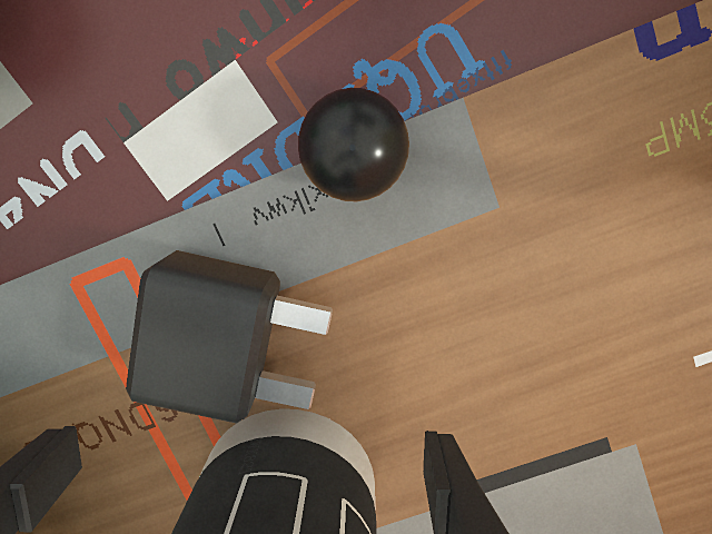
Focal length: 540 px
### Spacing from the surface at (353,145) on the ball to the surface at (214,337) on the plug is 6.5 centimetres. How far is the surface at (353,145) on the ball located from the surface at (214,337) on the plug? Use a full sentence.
Measured in 3D, the distance from the surface at (353,145) on the ball to the surface at (214,337) on the plug is 6.5 centimetres.

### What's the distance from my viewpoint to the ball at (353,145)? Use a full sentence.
The ball at (353,145) has a depth from the camera of 13.3 centimetres.

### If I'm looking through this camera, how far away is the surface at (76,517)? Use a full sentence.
The distance between the lens and the surface at (76,517) is 19.6 centimetres.

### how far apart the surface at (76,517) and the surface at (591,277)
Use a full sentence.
In the real scene, the surface at (76,517) and the surface at (591,277) are separated by 20 centimetres, point to point.

